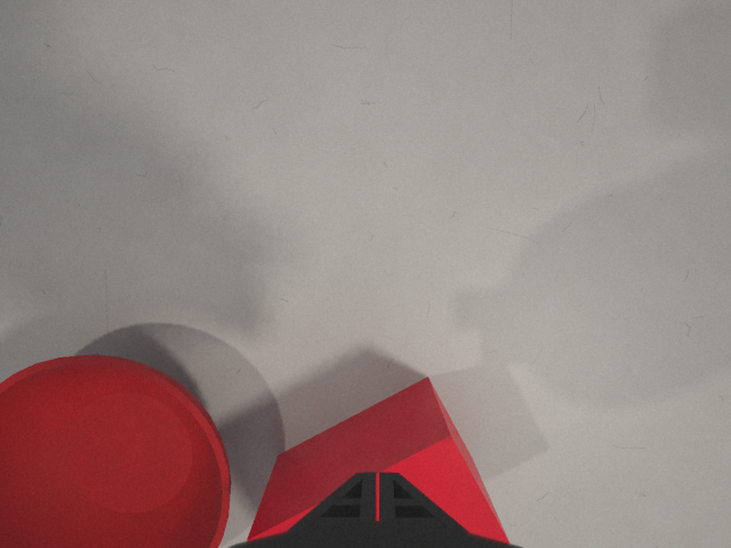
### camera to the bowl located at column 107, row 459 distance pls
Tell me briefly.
I'd say 233 mm.

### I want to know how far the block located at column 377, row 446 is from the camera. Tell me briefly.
I'd estimate 191 mm.

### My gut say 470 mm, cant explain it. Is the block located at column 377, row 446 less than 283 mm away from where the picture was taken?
Yep.

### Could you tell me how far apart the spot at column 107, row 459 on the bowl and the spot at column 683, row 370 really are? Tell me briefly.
254 mm or so.

